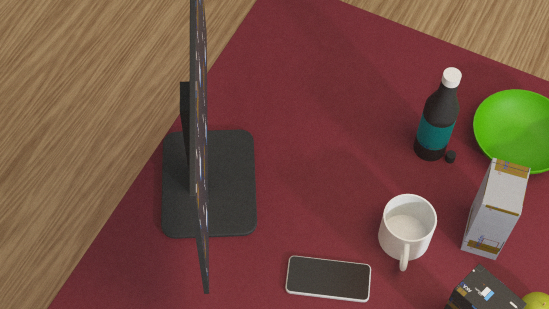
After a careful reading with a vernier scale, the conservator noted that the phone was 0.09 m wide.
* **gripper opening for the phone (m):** 0.09
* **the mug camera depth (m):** 2.06
